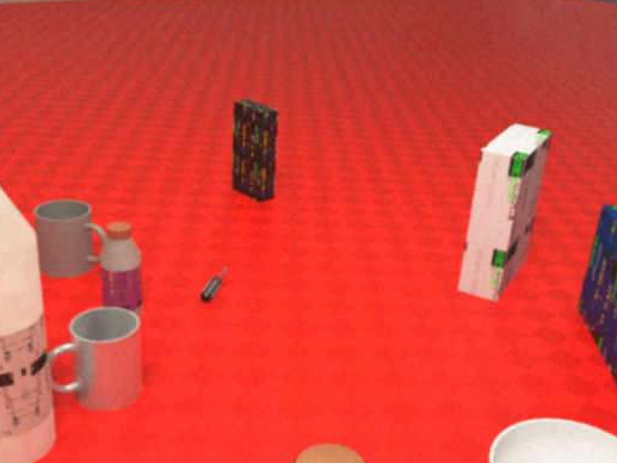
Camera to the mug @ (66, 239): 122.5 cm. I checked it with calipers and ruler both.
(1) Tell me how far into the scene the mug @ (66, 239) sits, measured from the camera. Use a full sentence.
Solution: The depth of the mug @ (66, 239) is 122.5 cm.
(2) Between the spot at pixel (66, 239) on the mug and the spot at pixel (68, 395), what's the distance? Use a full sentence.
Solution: As the crow flies, the spot at pixel (66, 239) on the mug to the spot at pixel (68, 395) is 33 cm.
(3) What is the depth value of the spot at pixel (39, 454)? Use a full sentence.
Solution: The distance between the lens and the spot at pixel (39, 454) is 86.5 cm.
